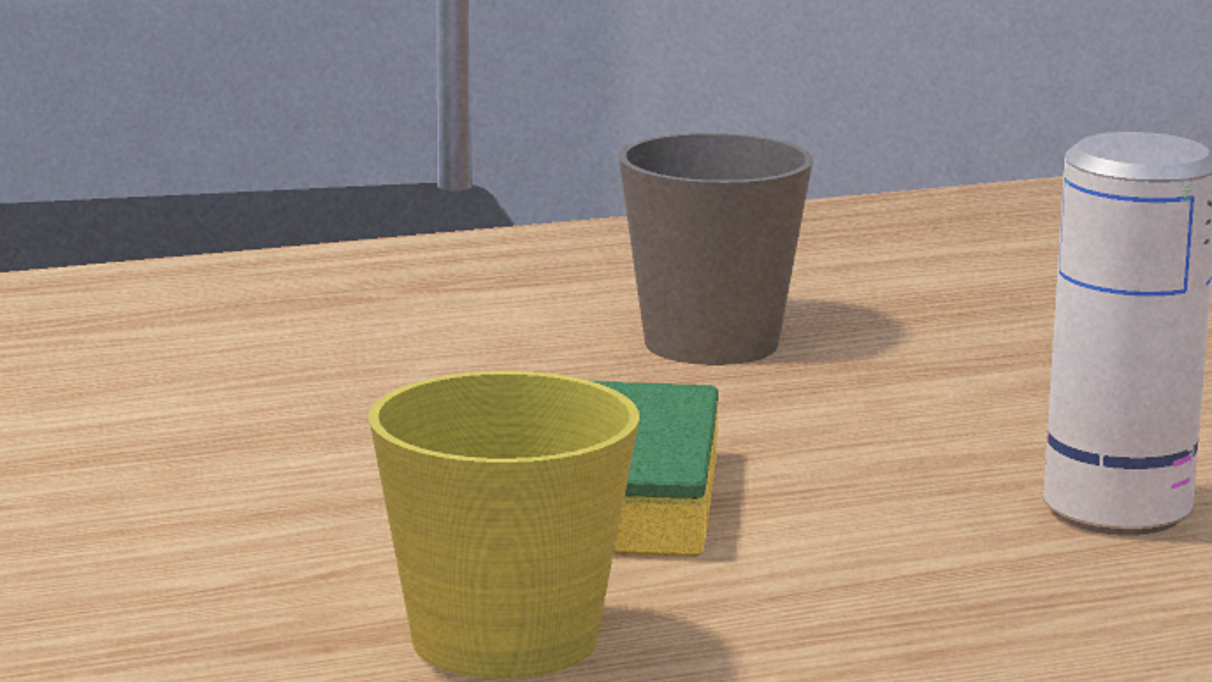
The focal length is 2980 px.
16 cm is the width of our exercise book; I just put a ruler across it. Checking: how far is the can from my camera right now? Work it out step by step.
Physical size ≈ 5.2 cm
Opposite edges: (1054, 327), (1205, 338)
Size in pixels = √((1205 - 1054)² + (338 - 327)²) = 151 px
Distance = focal length × physical size / size in pixels = 2980 × 5.2 / 151 = 102.6 cm
